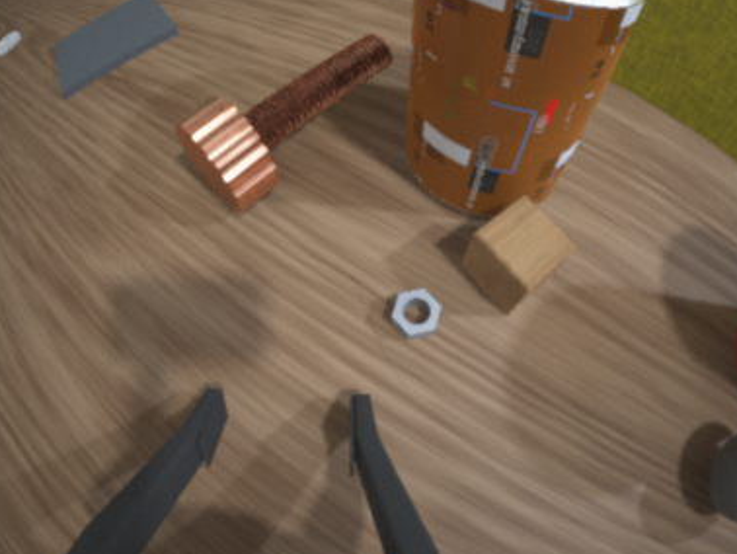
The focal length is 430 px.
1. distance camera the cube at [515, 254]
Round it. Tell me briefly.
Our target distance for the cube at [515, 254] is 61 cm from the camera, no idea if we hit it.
14 cm from the camera.
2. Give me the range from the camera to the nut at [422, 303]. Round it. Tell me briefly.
It's about 16 cm away.
